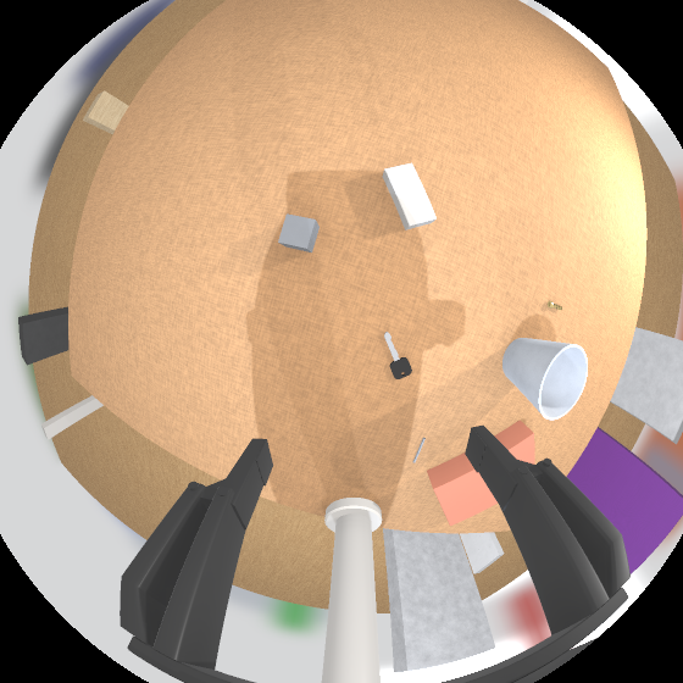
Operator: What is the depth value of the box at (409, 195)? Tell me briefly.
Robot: I'd say 8.1 inches.
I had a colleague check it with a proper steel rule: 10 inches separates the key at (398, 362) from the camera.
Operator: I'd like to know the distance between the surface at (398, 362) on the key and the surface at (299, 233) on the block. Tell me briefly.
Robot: Straight line: 6.4 inches.
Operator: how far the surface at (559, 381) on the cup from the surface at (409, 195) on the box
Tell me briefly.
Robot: Straight line: 10.4 inches.
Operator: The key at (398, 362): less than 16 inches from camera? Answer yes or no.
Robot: yes
